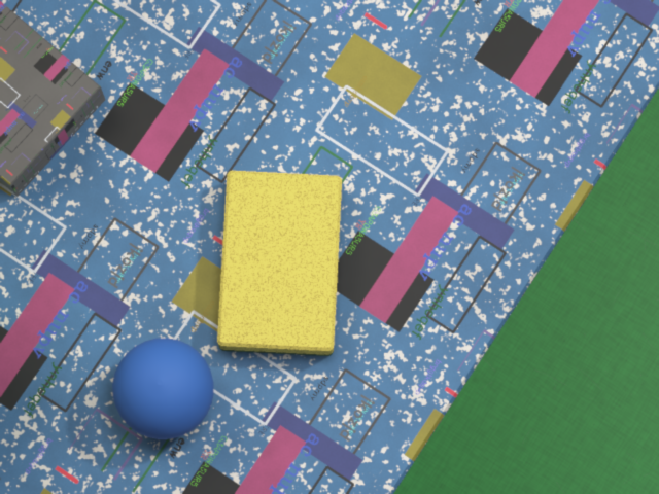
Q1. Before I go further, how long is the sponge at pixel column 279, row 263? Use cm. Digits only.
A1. 11

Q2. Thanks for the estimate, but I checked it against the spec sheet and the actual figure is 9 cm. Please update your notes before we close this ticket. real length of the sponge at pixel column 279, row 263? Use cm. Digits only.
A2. 9

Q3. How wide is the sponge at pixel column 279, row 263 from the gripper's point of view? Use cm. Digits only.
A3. 6

